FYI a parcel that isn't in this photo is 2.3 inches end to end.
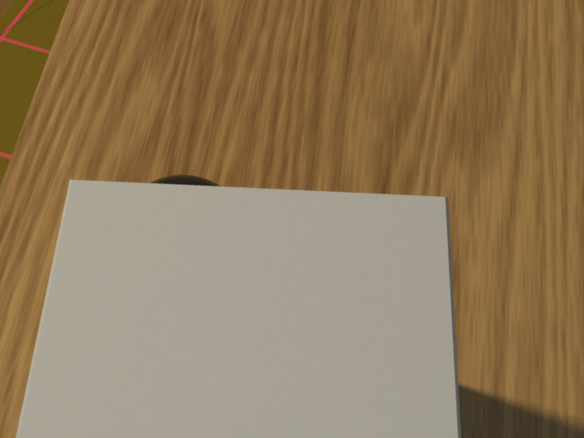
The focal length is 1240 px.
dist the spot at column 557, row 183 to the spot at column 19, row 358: 7.2 inches
